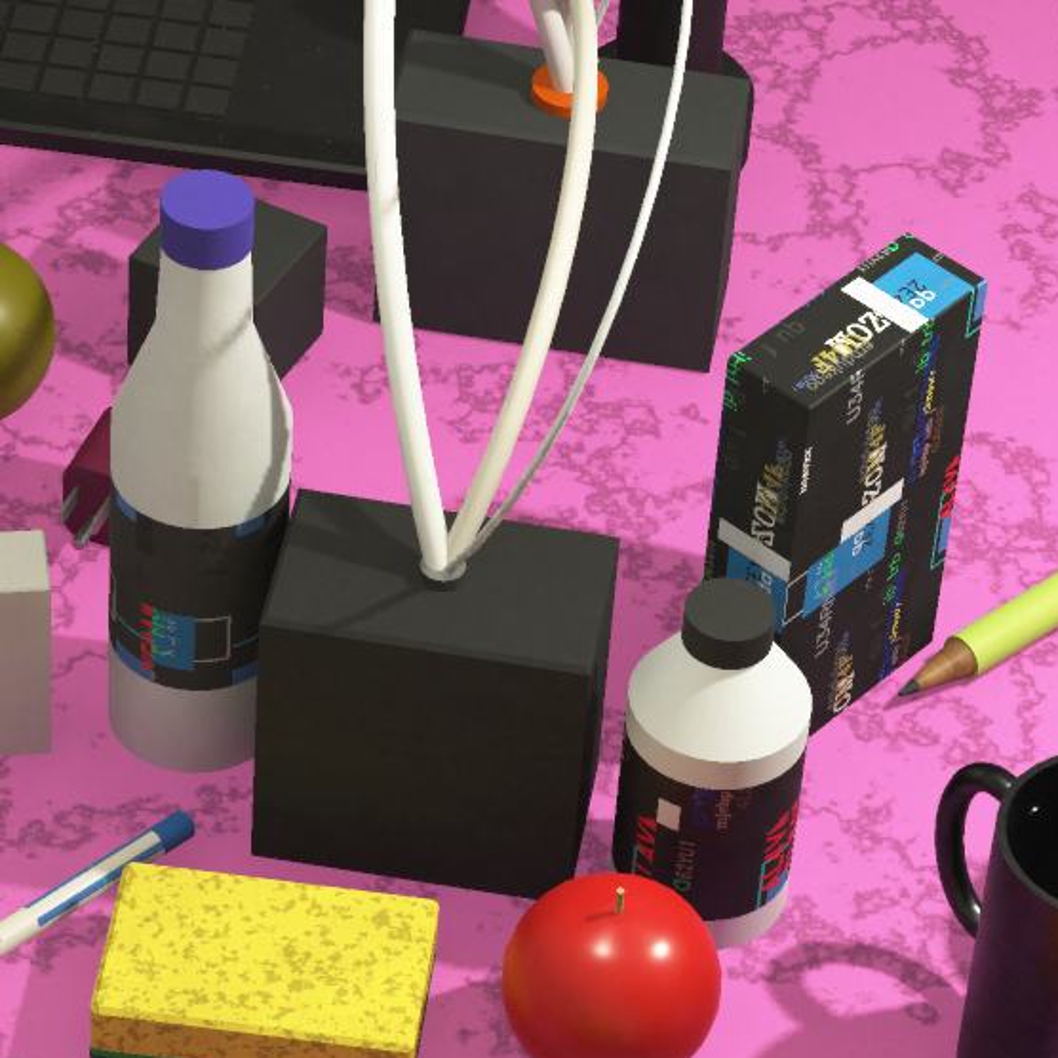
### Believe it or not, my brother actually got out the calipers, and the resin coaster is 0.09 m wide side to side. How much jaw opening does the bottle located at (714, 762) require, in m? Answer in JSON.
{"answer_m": 0.06}

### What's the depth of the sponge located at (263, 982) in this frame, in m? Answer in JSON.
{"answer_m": 1.75}

